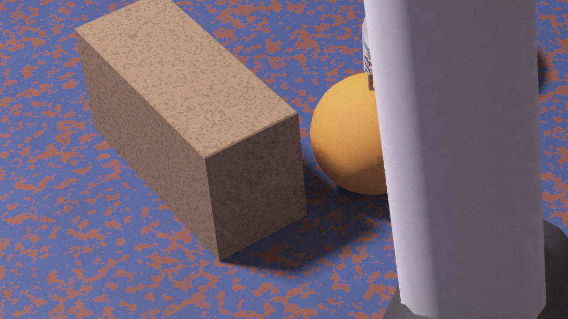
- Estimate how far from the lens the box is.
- Close to 28.4 in.
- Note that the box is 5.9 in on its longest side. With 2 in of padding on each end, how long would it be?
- Going by the figure you gave, it's 9.9 in.
